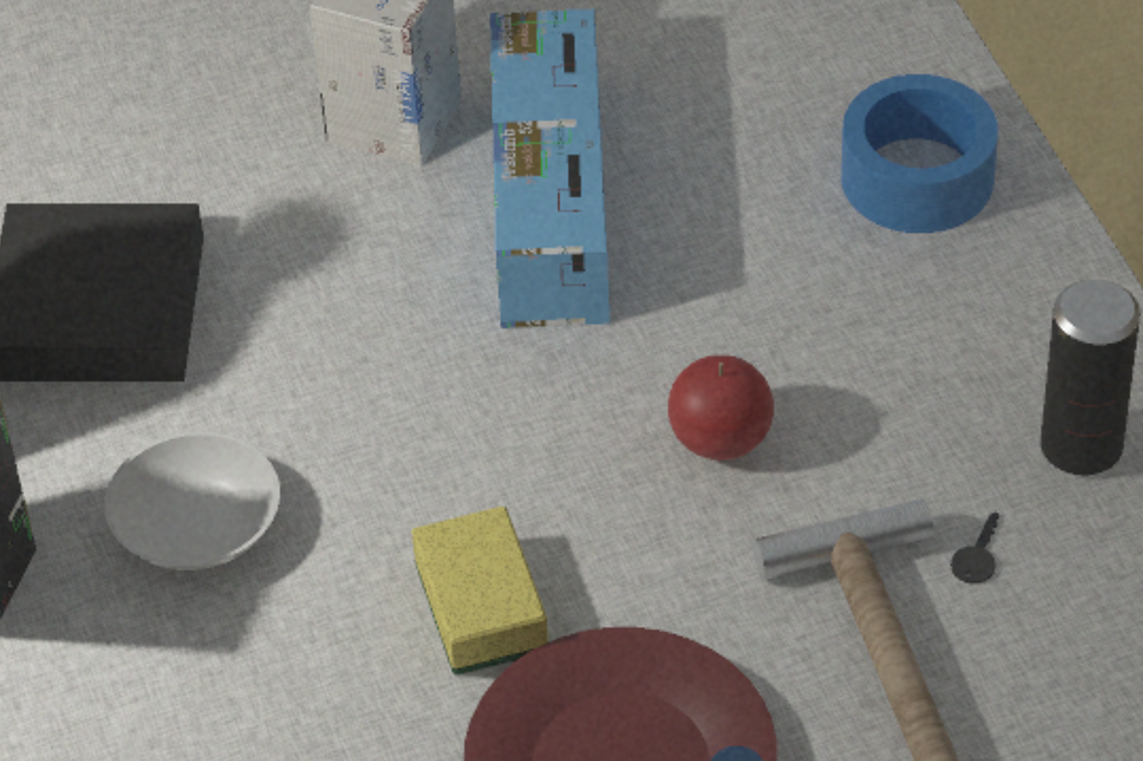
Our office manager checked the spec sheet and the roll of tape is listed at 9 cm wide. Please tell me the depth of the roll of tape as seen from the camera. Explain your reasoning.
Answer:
Physical span = 9.0 cm (given)
Edge pixels: (842, 153), (995, 153)
Span in the image = 995 - 842 = 153 px
Focal length ≈ 3600 px
Distance = focal length × physical span / span in the image = 3600 × 9.0 / 153 = 211.8 cm
